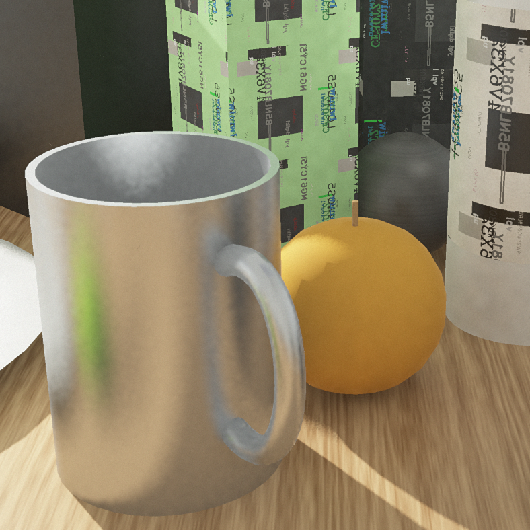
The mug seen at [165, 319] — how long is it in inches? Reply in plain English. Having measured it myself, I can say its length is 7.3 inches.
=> It's 7.3 inches long.
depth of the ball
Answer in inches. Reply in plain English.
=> The camera is 29.7 inches from the ball.
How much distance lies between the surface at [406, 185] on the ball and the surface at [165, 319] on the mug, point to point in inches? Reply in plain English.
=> It comes to 12.1 inches.
